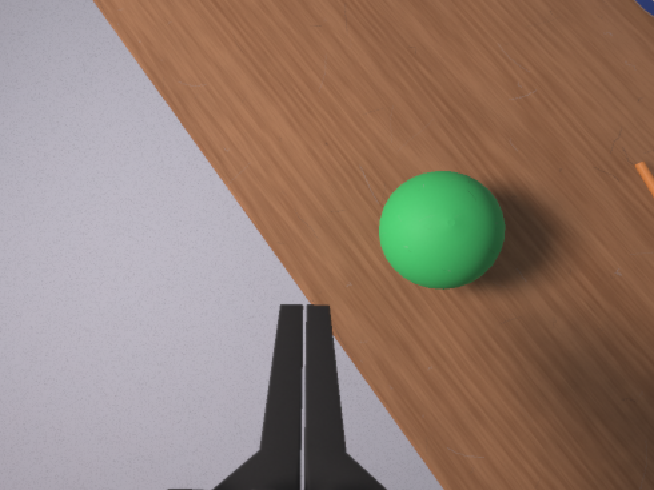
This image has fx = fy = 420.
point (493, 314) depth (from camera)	209 millimeters
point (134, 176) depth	1199 millimeters
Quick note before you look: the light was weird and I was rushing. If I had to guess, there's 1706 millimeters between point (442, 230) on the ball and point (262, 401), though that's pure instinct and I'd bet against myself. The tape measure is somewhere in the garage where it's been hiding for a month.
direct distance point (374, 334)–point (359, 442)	997 millimeters
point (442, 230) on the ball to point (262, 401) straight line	1071 millimeters
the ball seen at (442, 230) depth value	163 millimeters
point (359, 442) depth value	1093 millimeters
